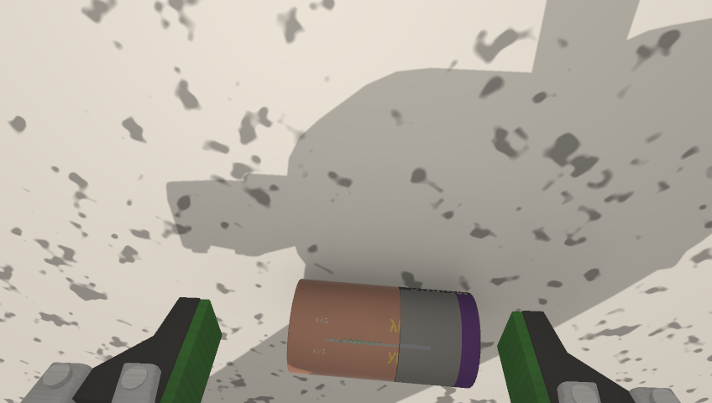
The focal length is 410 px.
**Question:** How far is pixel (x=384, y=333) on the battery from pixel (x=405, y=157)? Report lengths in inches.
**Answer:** 2

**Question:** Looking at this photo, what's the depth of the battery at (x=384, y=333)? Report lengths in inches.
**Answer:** 4

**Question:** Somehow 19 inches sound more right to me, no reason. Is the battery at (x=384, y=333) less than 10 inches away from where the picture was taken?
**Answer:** Yes.

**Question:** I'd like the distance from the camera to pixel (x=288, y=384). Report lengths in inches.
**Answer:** 7

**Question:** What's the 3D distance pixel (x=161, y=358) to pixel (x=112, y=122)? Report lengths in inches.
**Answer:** 2

